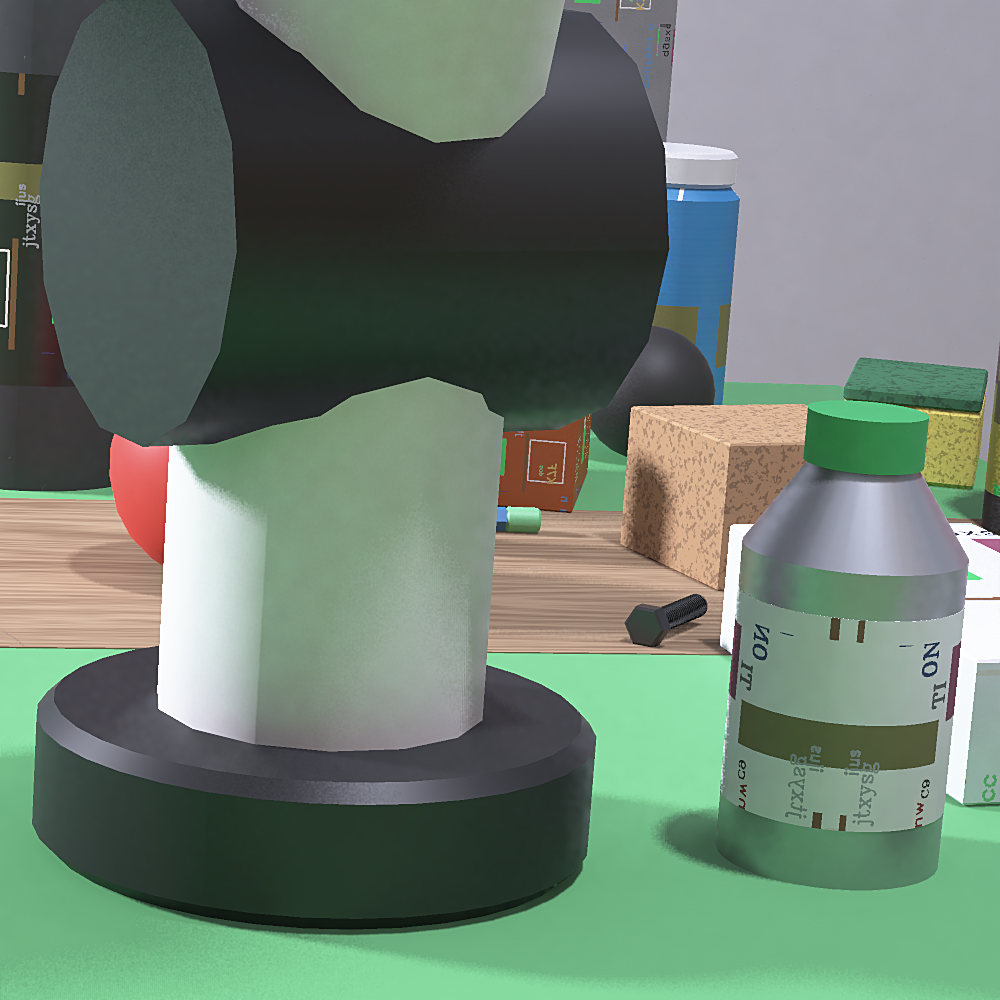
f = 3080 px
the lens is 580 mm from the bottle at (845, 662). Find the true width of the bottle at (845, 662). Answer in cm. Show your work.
Depth = 58.0 cm (from the question)
Edge pixels: (733, 634), (959, 655)
Size in pixels = √((959 - 733)² + (655 - 634)²) = 227 px
True size = depth · size in pixels / focal length = 58.0 · 227 / 3080 = 4.3 cm
